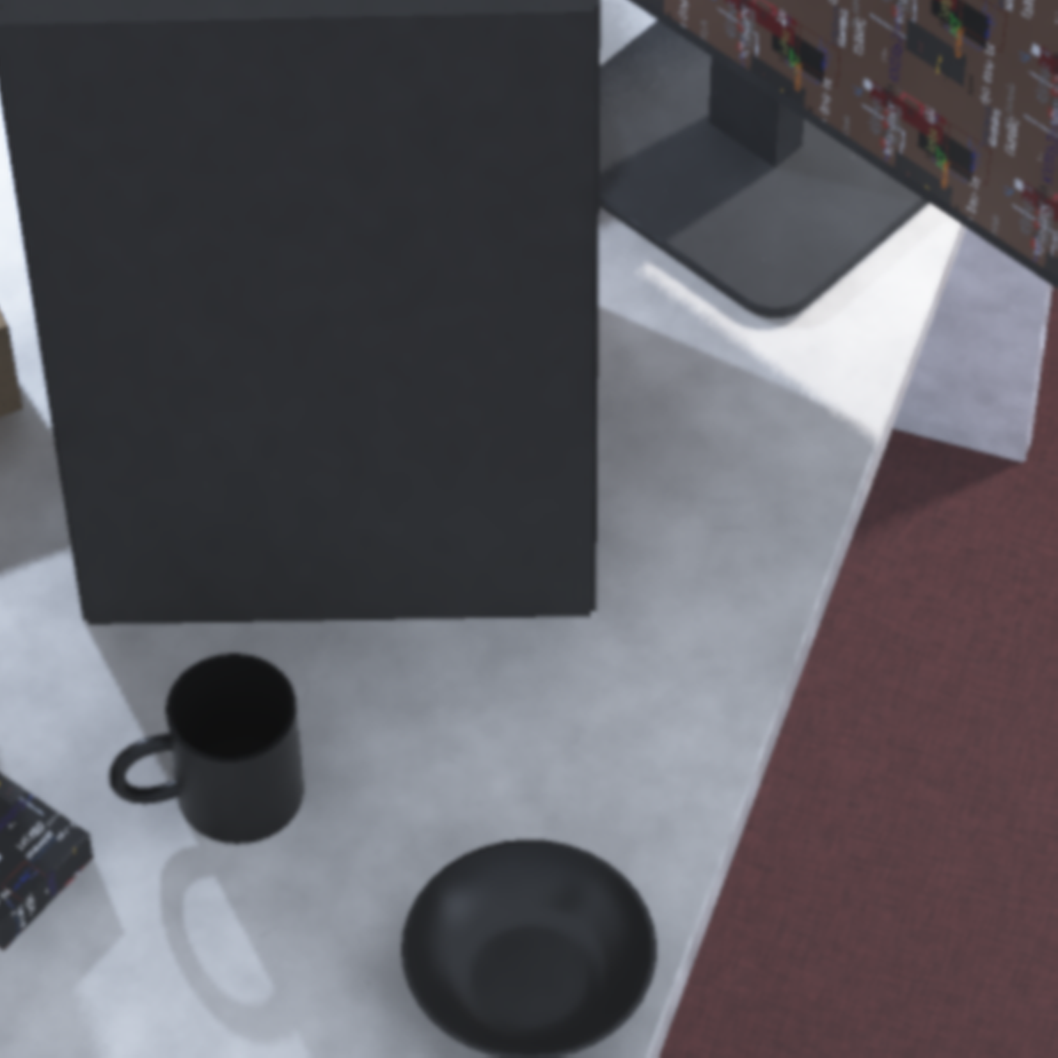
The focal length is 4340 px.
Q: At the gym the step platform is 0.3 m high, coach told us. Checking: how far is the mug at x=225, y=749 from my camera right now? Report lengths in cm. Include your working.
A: Actual size ≈ 8.3 cm
Edges: (165, 716), (303, 778)
Apparent size = √((303 − 165)² + (778 − 716)²) = 151 px
Distance from the camera = focal length × actual size / apparent size = 4340 × 8.3 / 151 = 238.6 cm
